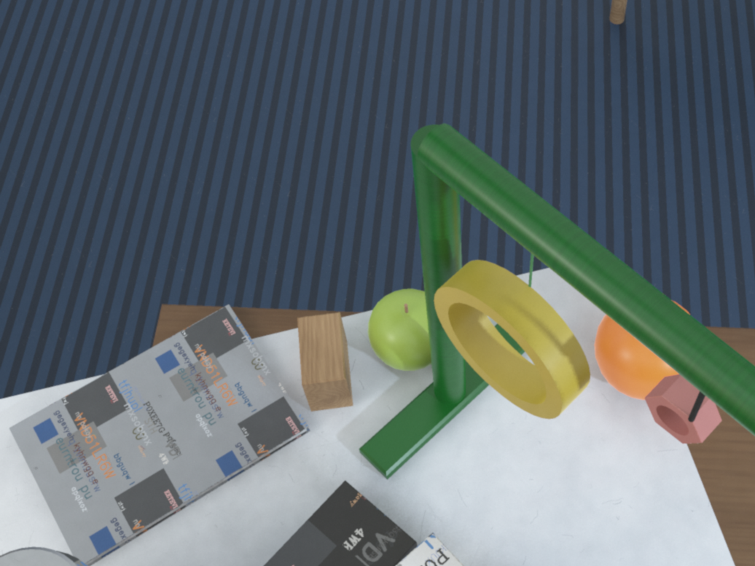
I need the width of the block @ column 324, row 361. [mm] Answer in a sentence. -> It measures about 35 mm.
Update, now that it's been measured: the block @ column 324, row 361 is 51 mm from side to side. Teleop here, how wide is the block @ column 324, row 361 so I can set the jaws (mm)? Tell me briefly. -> 51 mm, going by the figure you gave.
